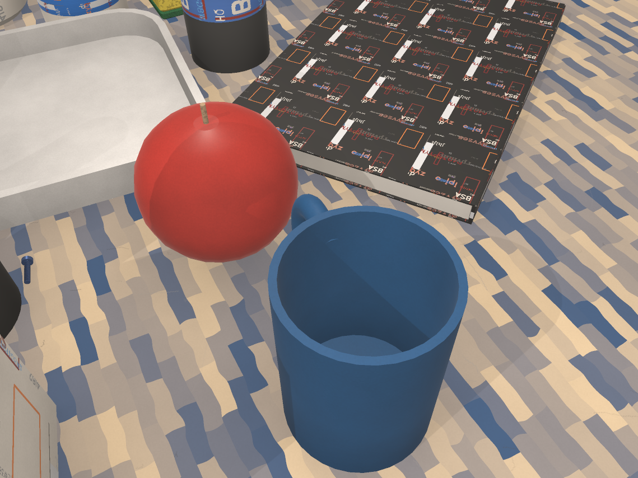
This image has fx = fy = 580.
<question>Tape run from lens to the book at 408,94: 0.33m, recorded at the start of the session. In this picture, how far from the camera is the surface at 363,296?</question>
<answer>0.217m</answer>
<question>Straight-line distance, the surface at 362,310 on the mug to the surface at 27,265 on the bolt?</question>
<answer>0.154m</answer>
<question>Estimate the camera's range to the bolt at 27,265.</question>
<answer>0.263m</answer>
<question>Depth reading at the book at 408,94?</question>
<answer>0.33m</answer>
